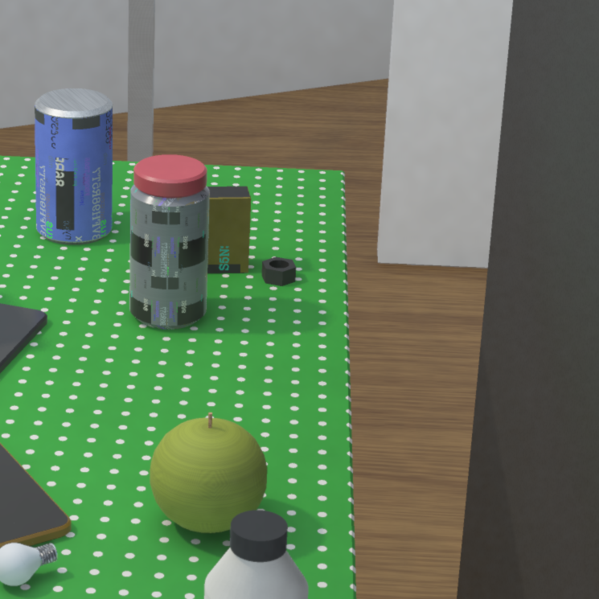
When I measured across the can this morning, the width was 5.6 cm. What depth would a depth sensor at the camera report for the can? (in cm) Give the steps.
Physical size = 5.6 cm (from the question)
Edges: (35, 166), (112, 166)
Size in the image = 112 − 35 = 77 px
Focal length ≈ 1880 px
Depth = focal length × physical size / size in the image = 1880 × 5.6 / 77 = 136.7 cm
